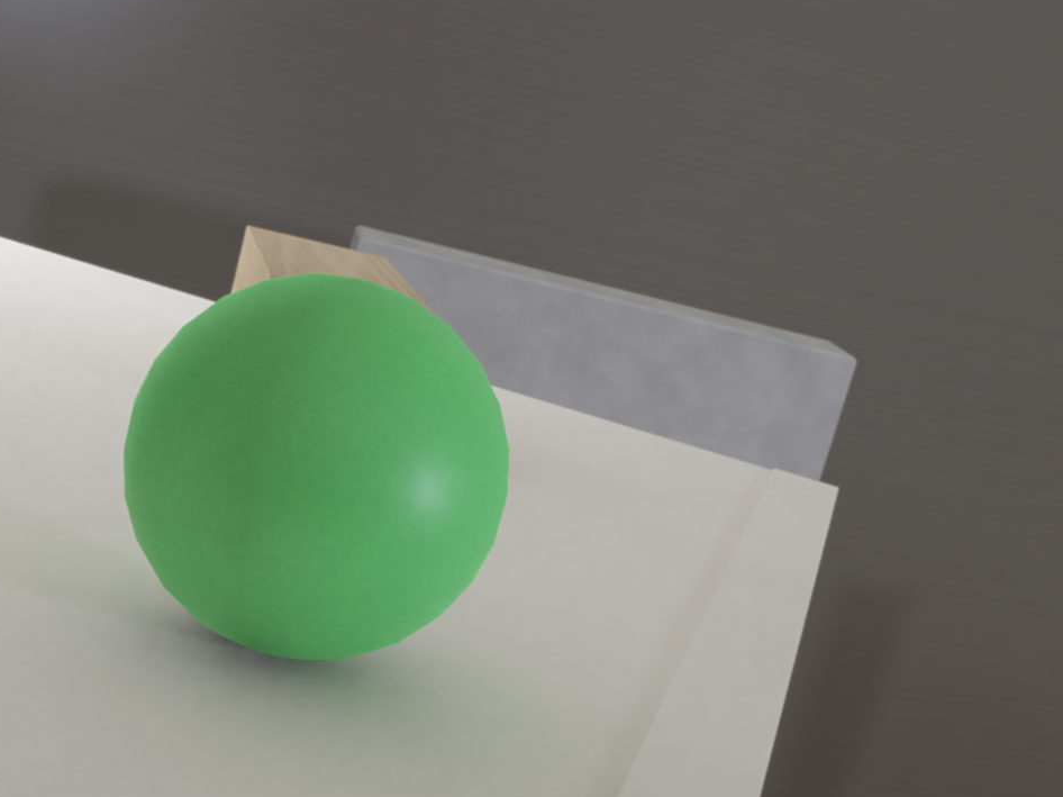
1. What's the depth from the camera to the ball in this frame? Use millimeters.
Approx. 214 mm
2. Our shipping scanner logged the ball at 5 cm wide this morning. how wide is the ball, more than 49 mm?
Yep
